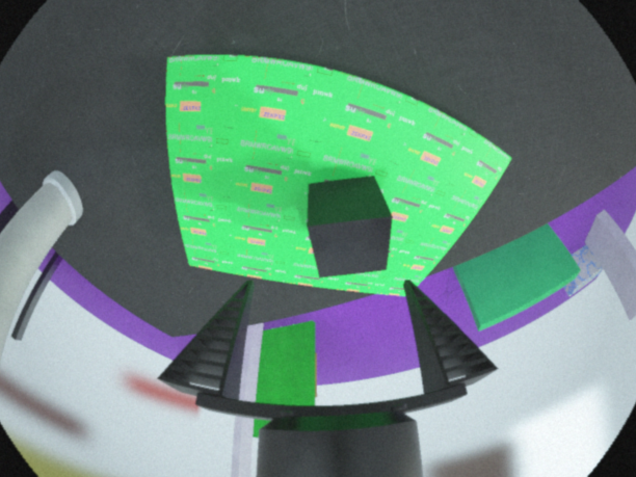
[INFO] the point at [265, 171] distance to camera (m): 0.143
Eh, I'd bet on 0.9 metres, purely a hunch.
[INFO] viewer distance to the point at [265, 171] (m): 0.143
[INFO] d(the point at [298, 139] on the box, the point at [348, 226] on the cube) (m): 0.062
